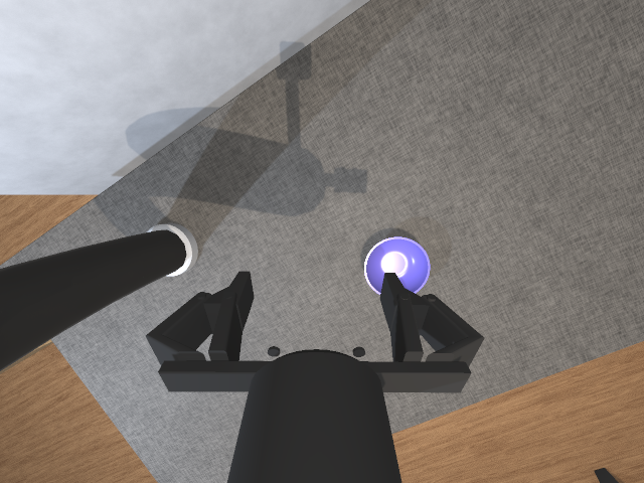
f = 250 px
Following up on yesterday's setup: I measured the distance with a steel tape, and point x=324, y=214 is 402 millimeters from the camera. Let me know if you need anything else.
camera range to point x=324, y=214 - 402 millimeters
